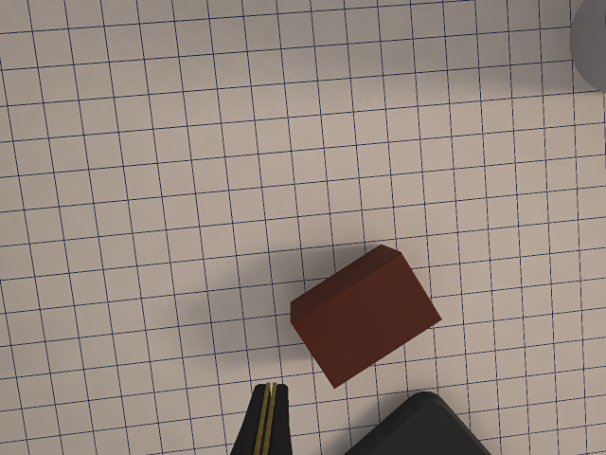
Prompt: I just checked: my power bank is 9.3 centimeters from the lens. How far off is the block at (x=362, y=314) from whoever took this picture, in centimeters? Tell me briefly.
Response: Estimated at 11 centimeters.

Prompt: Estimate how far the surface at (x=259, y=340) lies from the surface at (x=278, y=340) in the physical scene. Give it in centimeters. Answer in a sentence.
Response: The distance is about 0.8 centimeters.

